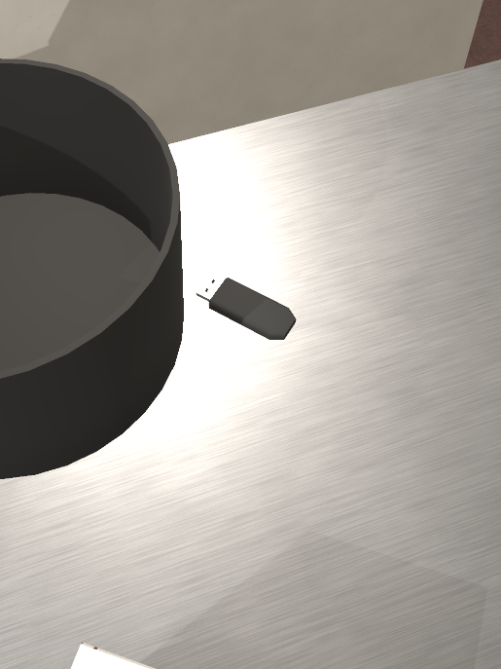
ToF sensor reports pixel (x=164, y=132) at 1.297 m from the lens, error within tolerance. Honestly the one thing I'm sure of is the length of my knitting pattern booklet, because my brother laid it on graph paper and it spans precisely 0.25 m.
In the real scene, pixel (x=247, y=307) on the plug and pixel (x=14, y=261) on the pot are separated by 0.162 m, point to point.
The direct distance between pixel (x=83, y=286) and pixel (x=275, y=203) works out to 0.15 m.
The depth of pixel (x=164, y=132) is 1.297 m.
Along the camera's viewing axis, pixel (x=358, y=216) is 0.631 m out.
